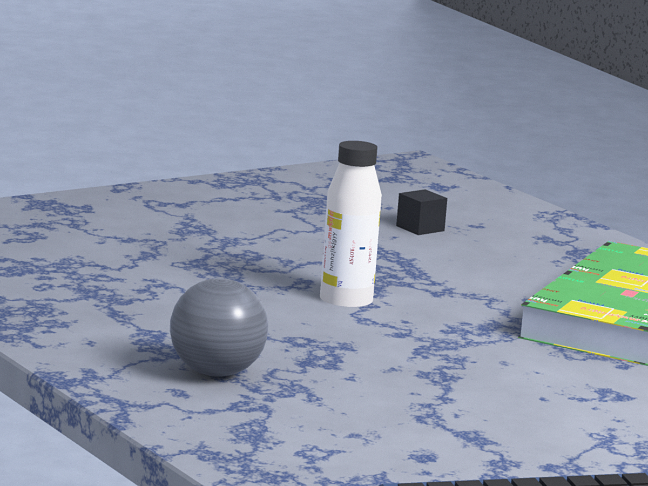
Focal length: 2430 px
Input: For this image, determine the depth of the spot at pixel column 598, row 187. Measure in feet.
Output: 16.4
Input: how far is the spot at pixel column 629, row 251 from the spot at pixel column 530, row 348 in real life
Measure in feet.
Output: 0.7
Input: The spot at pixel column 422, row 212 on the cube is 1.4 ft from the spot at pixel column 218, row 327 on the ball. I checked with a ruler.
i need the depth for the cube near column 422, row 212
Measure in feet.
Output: 6.6
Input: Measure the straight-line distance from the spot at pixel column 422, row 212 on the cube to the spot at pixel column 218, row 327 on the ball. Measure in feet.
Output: 1.4
